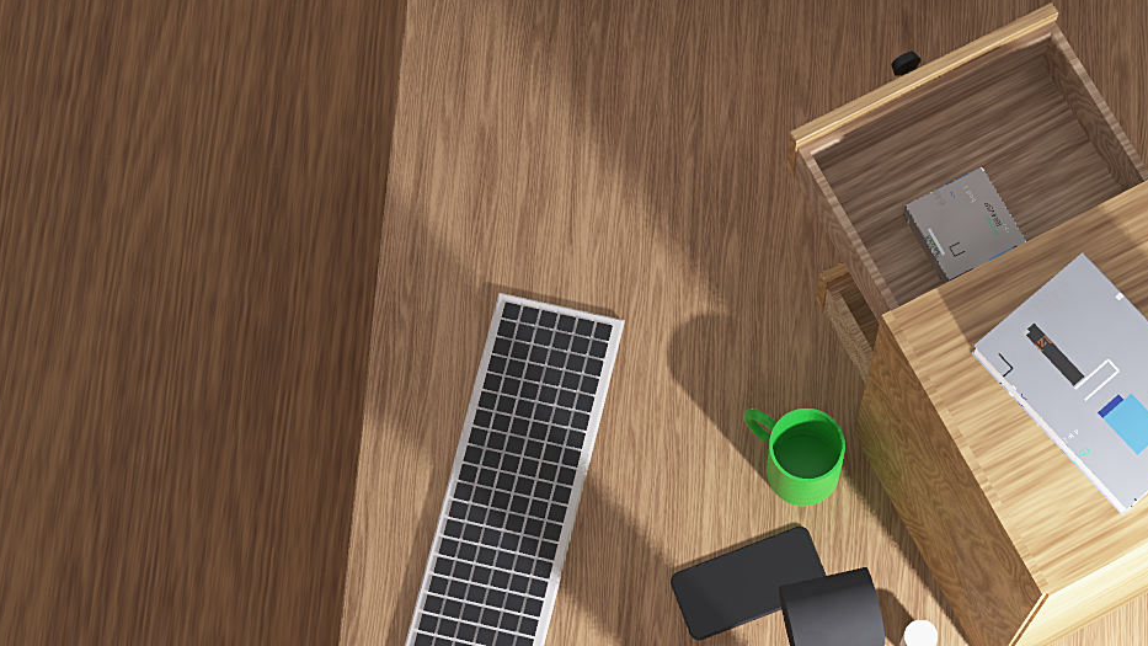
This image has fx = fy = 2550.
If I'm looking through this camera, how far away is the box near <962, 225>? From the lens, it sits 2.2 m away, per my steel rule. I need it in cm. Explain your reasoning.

Depth ≈ 220.0 cm (as stated)
No estimate is needed, so the answer is 220.0 cm.
